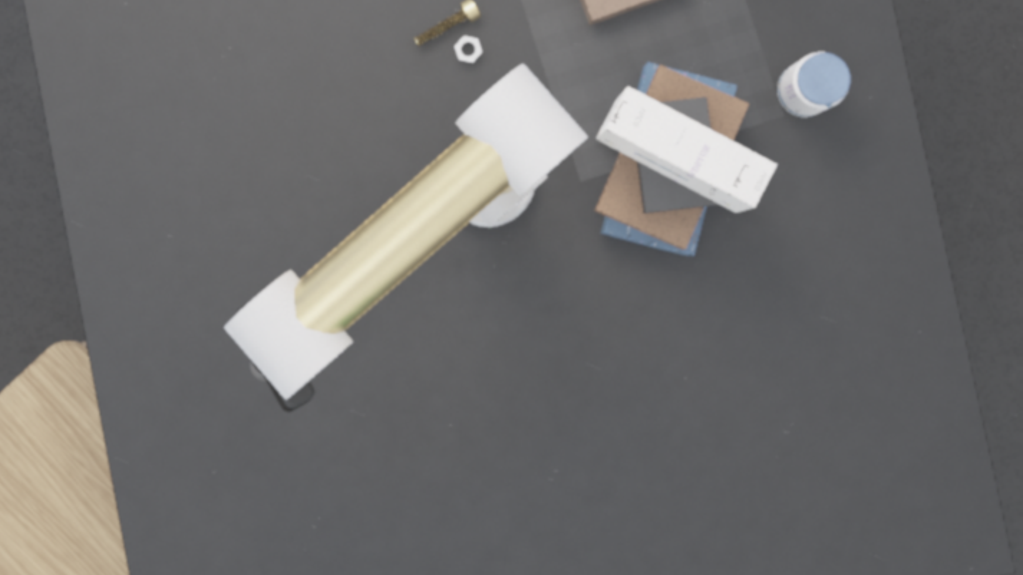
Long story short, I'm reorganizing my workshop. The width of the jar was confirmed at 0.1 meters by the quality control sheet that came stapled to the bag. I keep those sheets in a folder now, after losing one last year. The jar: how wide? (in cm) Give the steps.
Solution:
Actual size ≈ 10.0 cm, as given
There's nothing to calculate: the width is 10.0 cm.
